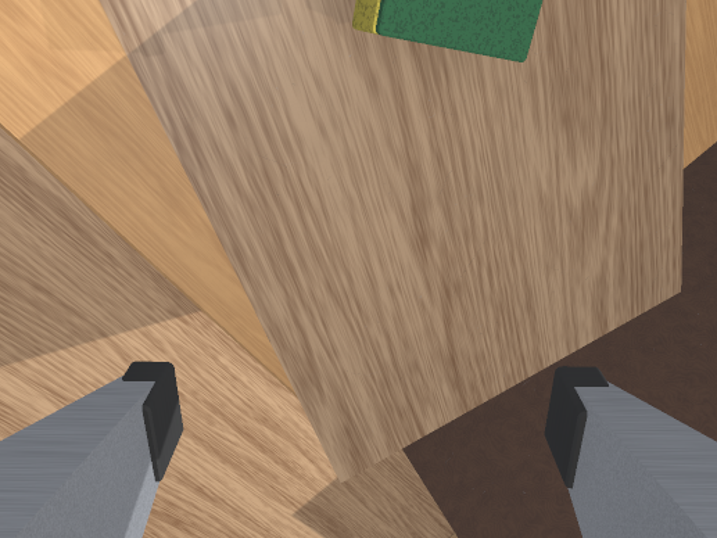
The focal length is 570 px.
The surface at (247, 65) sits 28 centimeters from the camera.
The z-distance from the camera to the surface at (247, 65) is 28 centimeters.
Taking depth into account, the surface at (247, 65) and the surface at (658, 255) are 35.9 centimeters apart.
